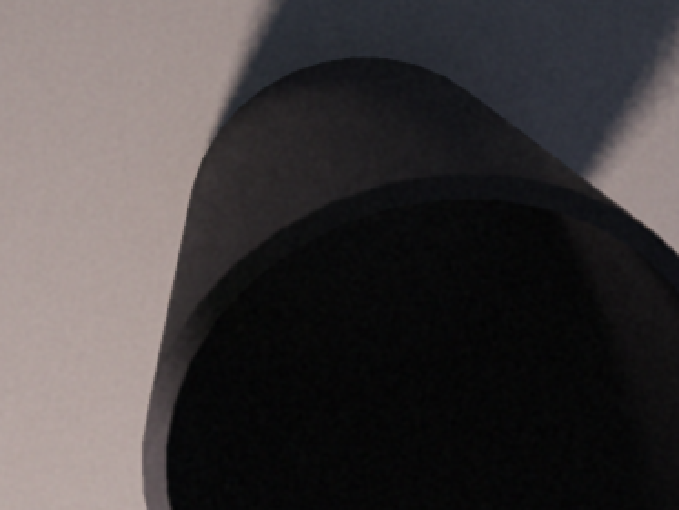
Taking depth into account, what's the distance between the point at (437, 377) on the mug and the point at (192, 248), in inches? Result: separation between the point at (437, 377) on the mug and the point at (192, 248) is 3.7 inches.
I'll go with the given 3.7 inches.

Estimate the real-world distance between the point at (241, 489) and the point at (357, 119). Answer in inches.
Straight line: 2.6 inches.

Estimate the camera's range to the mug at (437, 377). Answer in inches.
It's 8.8 inches away.

